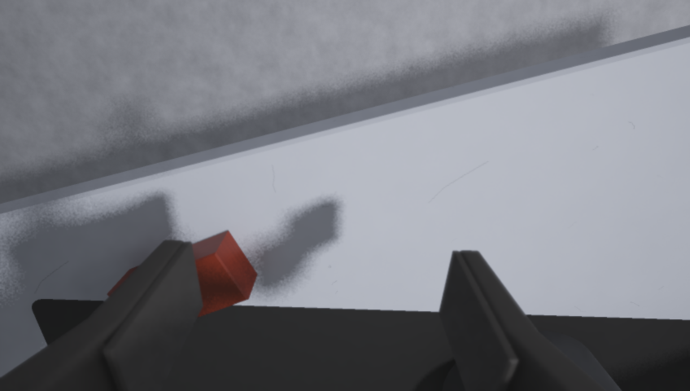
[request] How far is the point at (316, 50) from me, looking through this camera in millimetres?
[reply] 840 mm
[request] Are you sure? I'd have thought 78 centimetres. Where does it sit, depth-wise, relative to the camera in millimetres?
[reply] 840 mm
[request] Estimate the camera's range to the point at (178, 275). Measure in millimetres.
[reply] 85 mm
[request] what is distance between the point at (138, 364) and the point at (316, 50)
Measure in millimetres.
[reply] 869 mm
